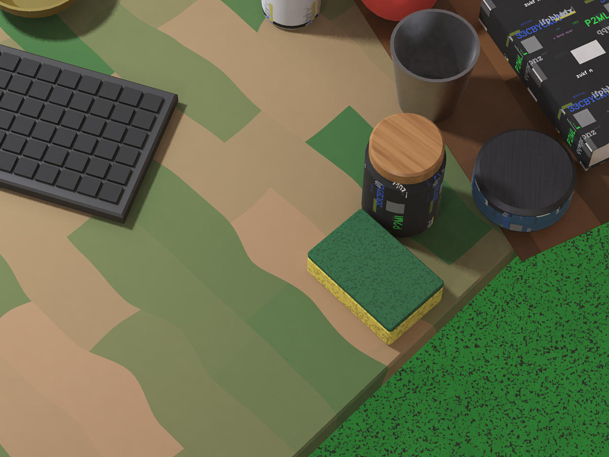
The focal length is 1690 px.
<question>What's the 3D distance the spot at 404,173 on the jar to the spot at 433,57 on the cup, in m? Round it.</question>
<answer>roughly 0.2 metres</answer>
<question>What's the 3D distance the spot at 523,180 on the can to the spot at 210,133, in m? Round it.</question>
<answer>roughly 0.3 metres</answer>
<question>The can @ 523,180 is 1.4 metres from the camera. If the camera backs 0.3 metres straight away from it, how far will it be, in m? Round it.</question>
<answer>1.7 metres</answer>
